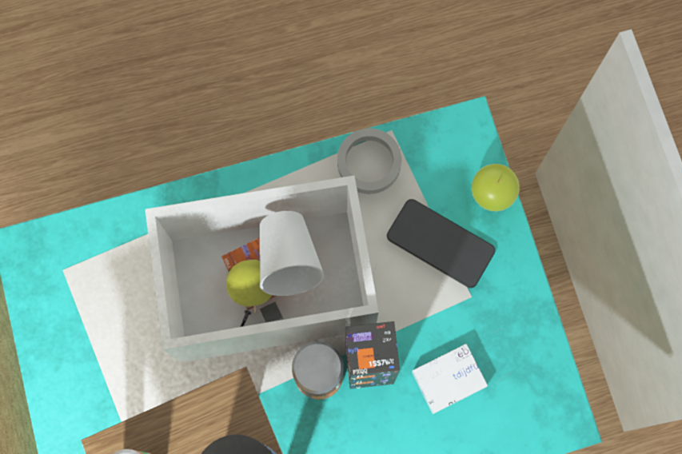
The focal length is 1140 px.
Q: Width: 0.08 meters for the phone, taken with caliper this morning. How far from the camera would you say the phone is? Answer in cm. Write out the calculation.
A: True size ≈ 8.0 cm (as stated)
Endpoints: (428, 263), (453, 222)
Apparent size = √((453 − 428)² + (263 − 222)²) = 48 px
Depth = focal length × true size / apparent size = 1140 × 8.0 / 48 = 190.0 cm
